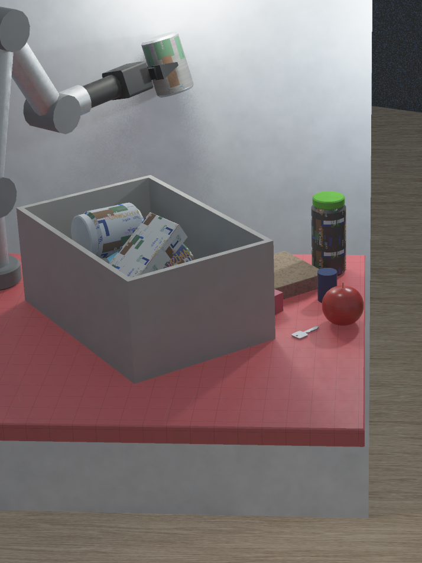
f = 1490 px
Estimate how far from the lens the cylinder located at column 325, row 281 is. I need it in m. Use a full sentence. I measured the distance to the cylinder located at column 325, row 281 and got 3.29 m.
Relative to the camera, the cylinder located at column 325, row 281 sits at a depth of 3.29 m.

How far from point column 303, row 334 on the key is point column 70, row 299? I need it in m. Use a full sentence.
As the crow flies, point column 303, row 334 on the key to point column 70, row 299 is 0.5 m.

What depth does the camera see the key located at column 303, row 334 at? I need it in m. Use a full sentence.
The distance between the lens and the key located at column 303, row 334 is 3.16 m.

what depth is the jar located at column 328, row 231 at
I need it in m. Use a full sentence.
The camera sees the jar located at column 328, row 231 at a depth of 3.39 m.

